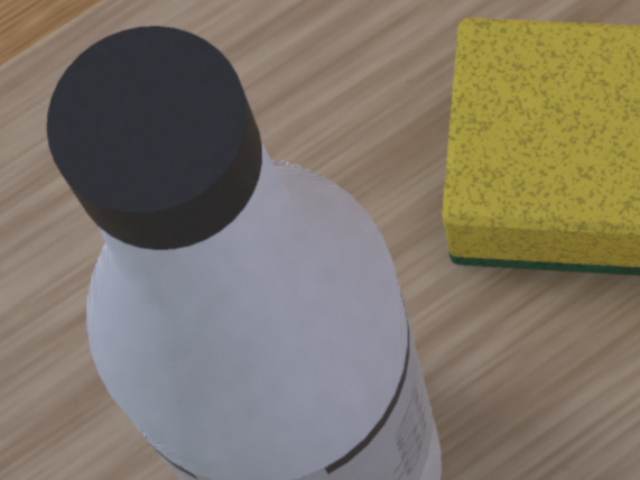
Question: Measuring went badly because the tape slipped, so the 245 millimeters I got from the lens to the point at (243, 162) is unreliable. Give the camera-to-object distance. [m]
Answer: 0.306 m.

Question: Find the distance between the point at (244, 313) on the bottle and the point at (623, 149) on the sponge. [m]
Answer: 0.181 m.

